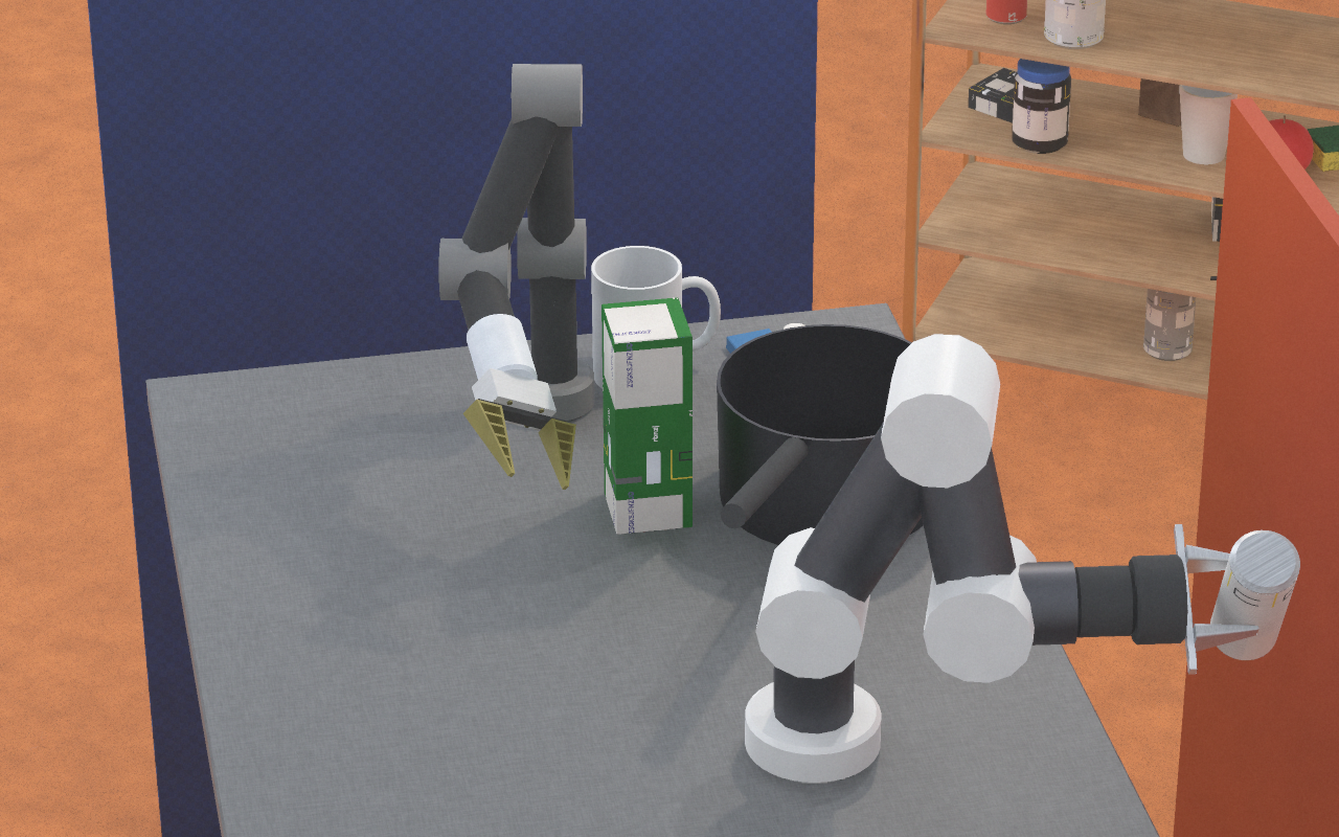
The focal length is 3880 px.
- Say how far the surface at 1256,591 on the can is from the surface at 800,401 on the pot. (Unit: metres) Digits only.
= 0.68
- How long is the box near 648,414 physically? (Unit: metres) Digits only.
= 0.21
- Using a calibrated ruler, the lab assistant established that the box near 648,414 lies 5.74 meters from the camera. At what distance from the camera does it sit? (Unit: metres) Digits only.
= 5.74
